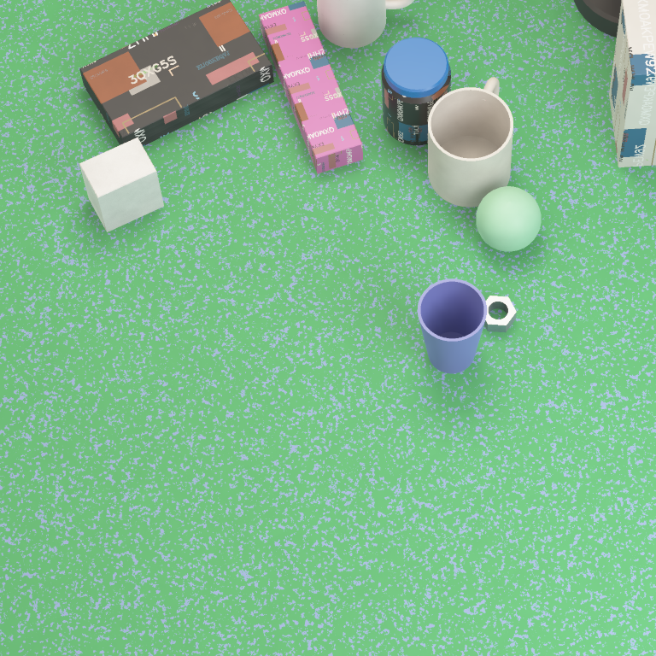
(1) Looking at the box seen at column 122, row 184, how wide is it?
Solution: 0.08 m.
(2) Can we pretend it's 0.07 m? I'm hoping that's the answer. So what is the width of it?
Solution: 0.08 m.
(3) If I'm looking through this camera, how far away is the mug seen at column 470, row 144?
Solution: 2.42 m.
